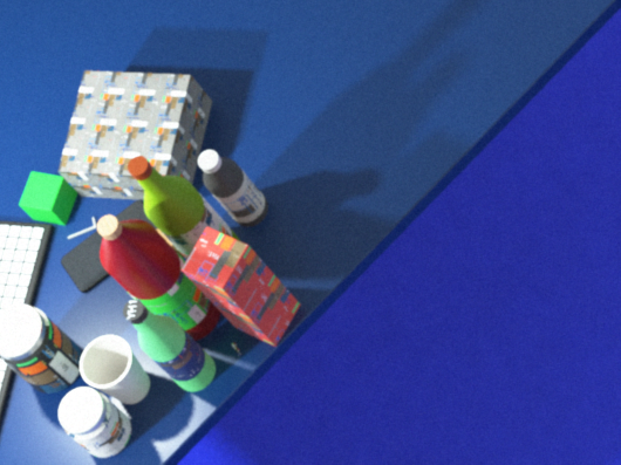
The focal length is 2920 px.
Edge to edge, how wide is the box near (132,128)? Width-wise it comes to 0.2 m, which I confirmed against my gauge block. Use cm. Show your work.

Physical size = 20.0 cm (from the question)
Answer: 20.0 cm
